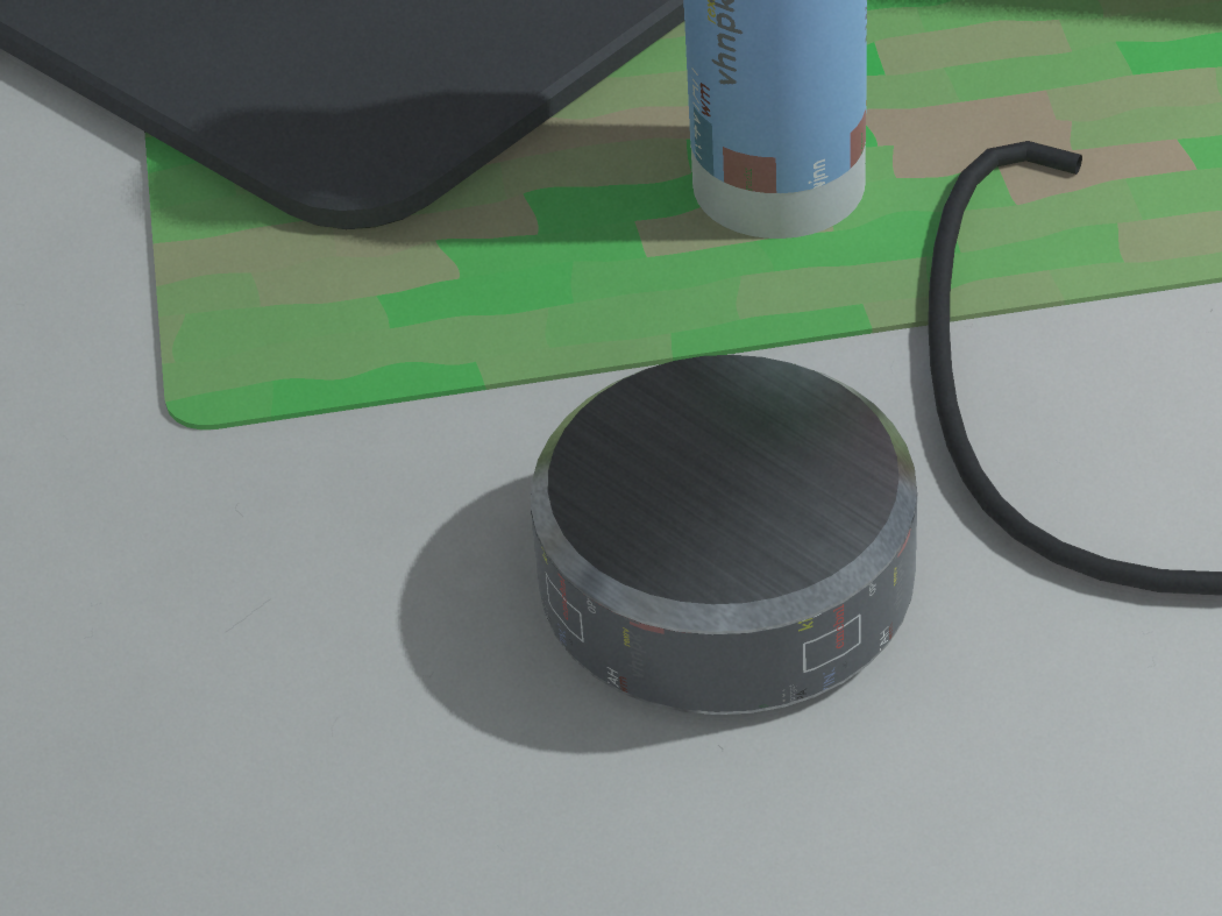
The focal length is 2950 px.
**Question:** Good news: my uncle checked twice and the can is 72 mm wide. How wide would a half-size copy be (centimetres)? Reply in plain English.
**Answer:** It works out to 3.6 cm.

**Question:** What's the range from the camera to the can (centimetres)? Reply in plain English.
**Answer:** Depth: 55.1 cm.

